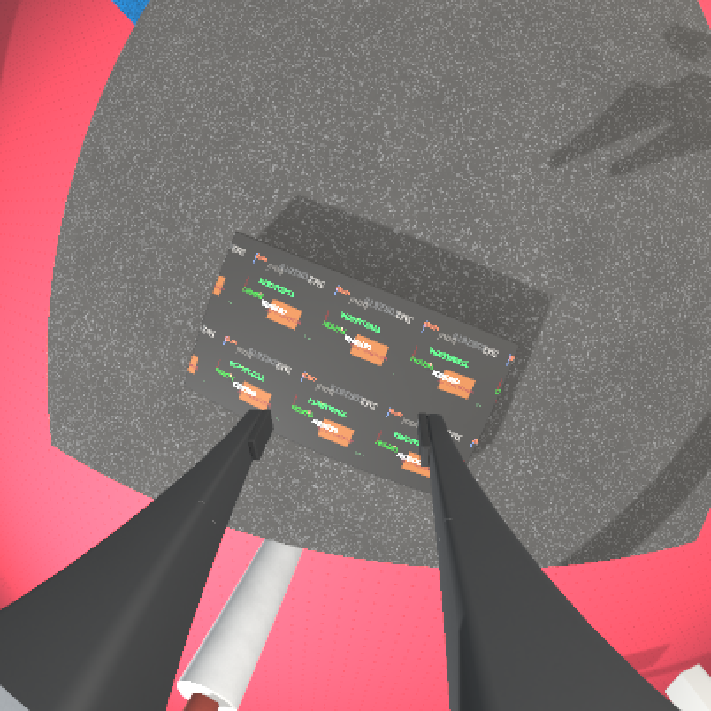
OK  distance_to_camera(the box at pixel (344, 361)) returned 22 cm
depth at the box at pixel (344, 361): 22 cm.
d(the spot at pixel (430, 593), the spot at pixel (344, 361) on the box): 105.4 cm.
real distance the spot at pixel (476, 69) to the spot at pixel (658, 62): 22.4 cm.
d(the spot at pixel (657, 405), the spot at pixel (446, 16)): 39 cm.
